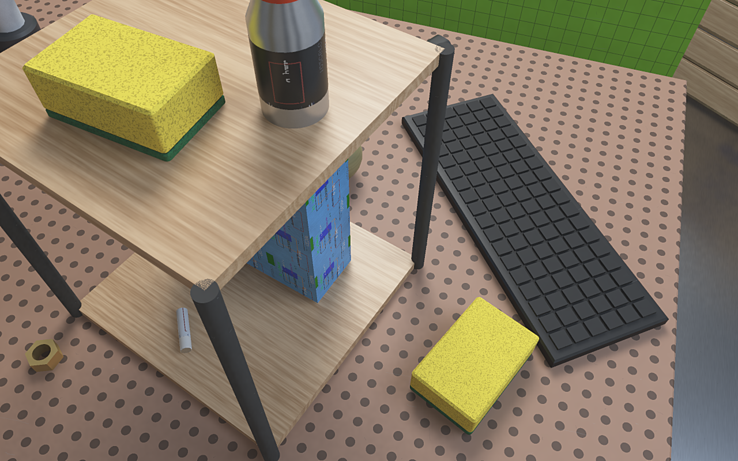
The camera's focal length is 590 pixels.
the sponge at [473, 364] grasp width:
7 centimetres
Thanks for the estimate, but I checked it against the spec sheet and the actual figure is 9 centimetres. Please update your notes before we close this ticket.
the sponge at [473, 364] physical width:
9 centimetres
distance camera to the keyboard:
82 centimetres
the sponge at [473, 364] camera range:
68 centimetres
